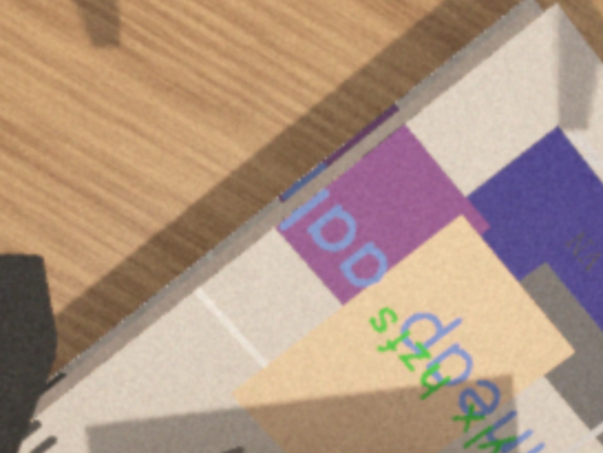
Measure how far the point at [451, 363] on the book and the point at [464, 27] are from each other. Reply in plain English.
Somewhere around 6 cm.
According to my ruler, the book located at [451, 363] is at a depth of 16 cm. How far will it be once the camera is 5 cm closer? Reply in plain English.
It works out to 11 cm.
